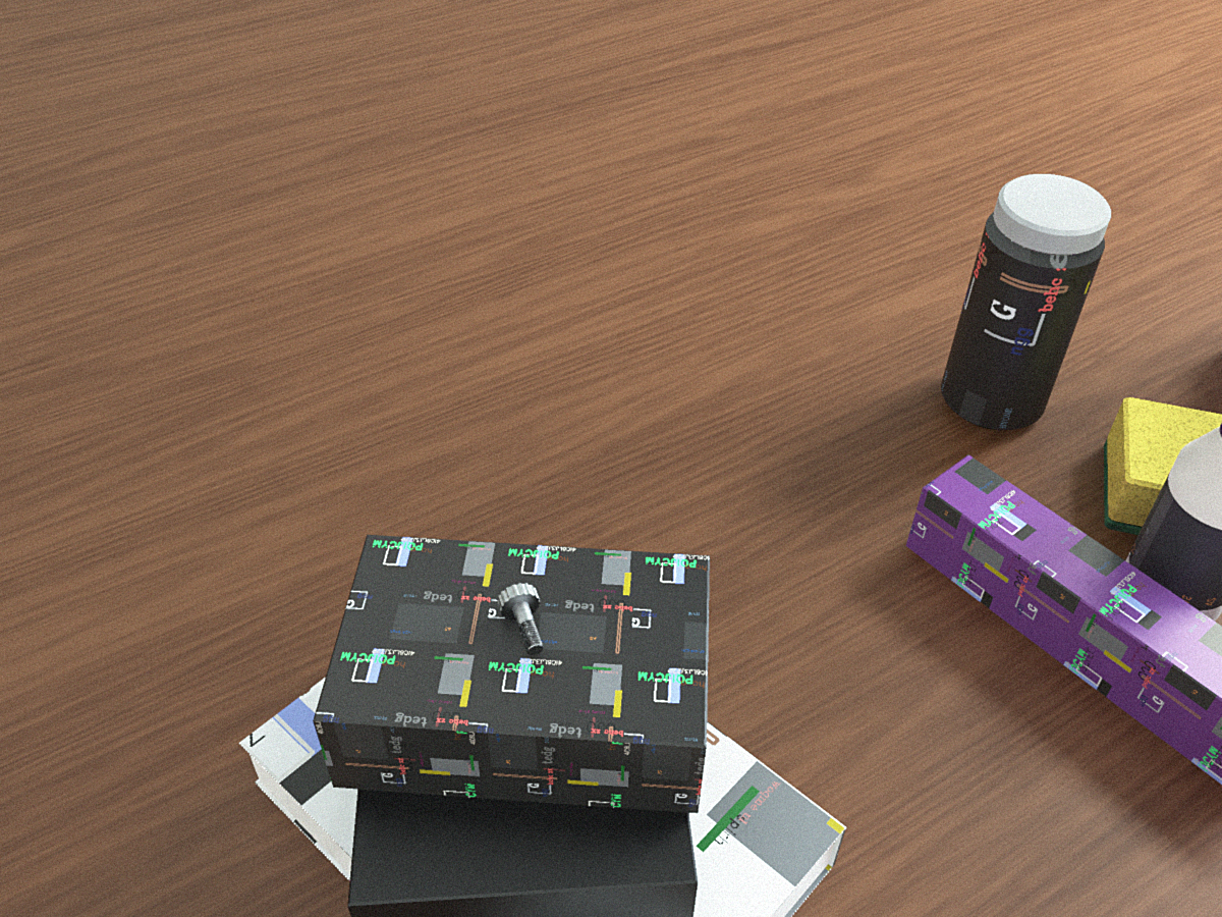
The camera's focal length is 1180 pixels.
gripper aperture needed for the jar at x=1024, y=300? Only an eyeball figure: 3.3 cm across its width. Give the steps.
Depth ≈ 62.9 cm
Opposite edges: (969, 281), (1076, 321)
Apparent size = √((1076 - 969)² + (321 - 281)²) = 114 px
Actual size = depth × apparent size / focal length = 62.9 × 114 / 1180 = 6.1 cm
